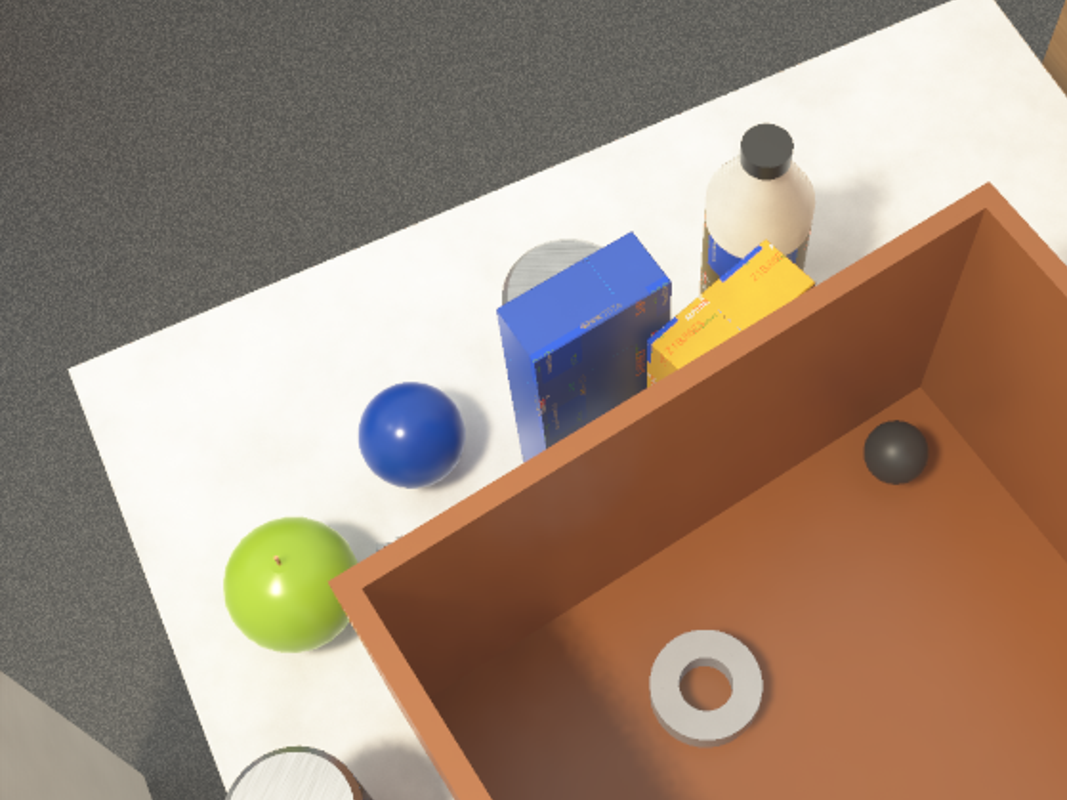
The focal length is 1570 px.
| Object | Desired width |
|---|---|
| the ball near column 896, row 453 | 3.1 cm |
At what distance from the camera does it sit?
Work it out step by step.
Actual size ≈ 3.8 cm
Endpoints: (873, 430), (918, 474)
Size in the image = √((918 − 873)² + (474 − 430)²) = 63 px
Depth = focal length × actual size ÷ size in the image = 1570 × 3.8 ÷ 63 = 94.7 cm
